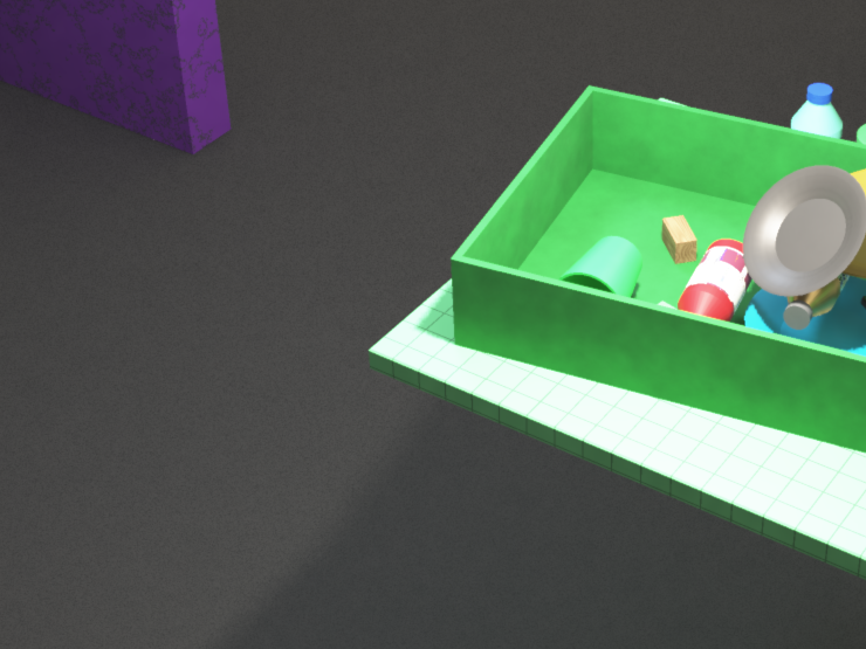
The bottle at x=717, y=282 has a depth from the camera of 6.7 feet.
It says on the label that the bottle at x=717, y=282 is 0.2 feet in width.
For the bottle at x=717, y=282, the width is 0.2 feet.
